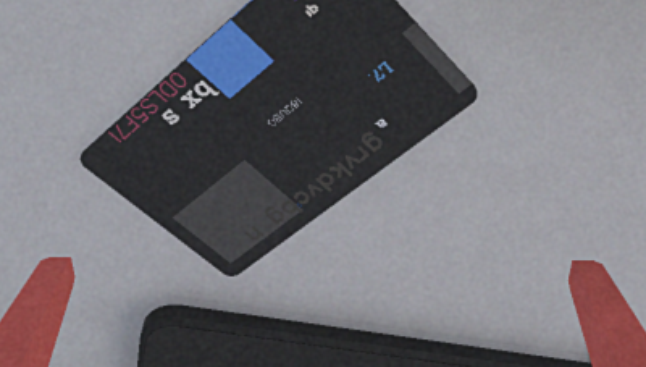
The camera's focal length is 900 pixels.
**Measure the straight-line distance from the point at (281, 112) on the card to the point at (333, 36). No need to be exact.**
0.02 m

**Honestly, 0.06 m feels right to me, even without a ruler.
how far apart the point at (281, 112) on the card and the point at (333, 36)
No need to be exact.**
0.02 m

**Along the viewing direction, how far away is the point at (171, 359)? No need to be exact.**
0.26 m

